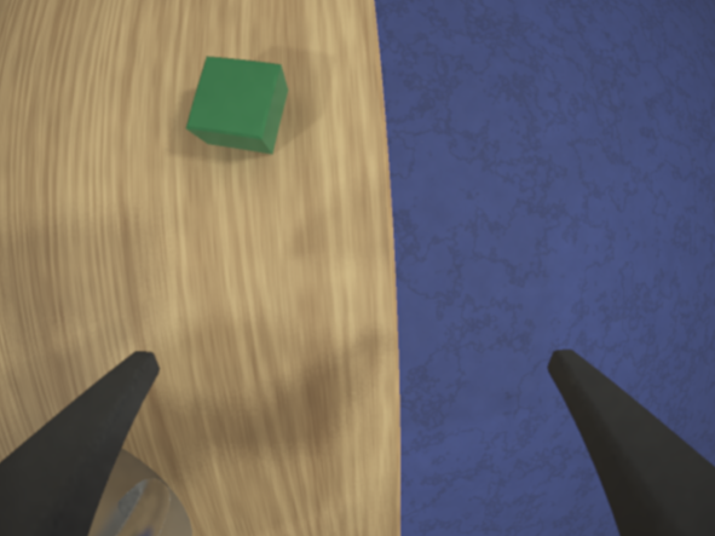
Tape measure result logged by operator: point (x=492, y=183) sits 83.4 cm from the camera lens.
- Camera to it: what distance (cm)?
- 83.4 cm
